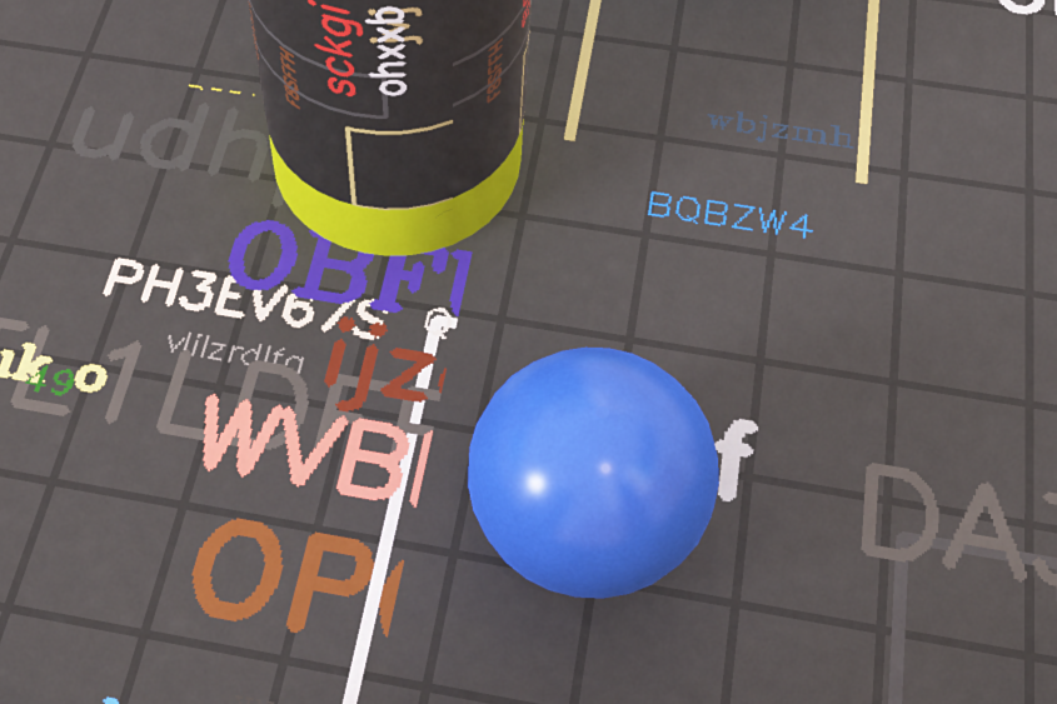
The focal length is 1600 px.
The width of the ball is 38mm.
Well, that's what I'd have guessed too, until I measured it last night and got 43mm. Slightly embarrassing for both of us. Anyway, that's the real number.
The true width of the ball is 43mm.
